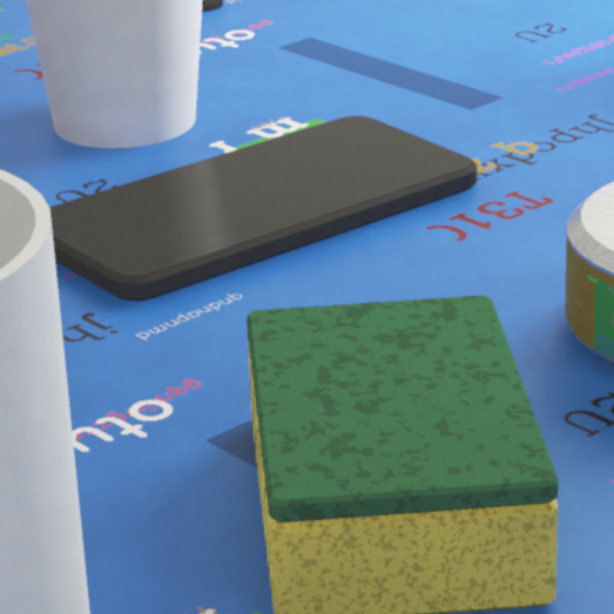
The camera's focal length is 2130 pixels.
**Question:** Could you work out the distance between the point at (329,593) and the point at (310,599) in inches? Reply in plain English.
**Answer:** Between the point at (329,593) and the point at (310,599), the distance is 0.2 inches.

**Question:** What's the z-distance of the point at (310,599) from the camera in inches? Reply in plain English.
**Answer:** Along the camera's viewing axis, the point at (310,599) is 19 inches out.

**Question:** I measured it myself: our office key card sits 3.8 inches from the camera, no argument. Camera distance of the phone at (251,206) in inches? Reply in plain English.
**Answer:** The camera sees the phone at (251,206) at a depth of 27.3 inches.

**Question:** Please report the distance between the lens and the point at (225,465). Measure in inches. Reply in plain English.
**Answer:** The z-distance from the camera to the point at (225,465) is 21.9 inches.

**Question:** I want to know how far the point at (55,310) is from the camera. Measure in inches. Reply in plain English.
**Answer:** The scene depth at the point at (55,310) is 16.7 inches.

